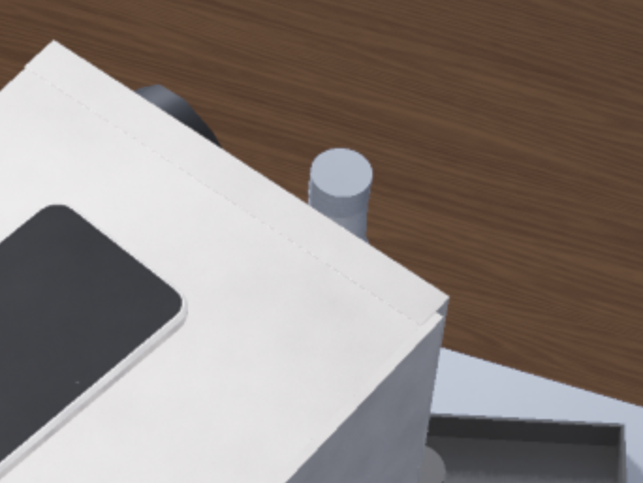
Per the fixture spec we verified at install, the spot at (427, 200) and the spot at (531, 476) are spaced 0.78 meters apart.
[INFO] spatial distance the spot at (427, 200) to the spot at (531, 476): 0.78 meters
